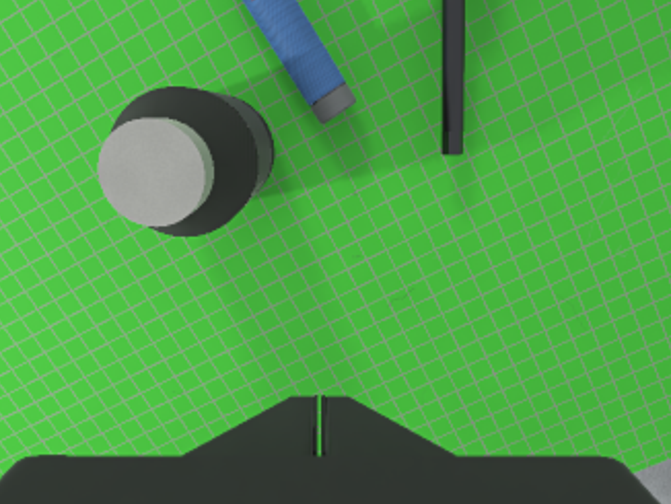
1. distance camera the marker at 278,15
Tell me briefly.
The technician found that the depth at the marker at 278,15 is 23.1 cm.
Depth: 23.1 cm.
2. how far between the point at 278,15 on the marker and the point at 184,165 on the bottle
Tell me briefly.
Straight line: 10.3 cm.
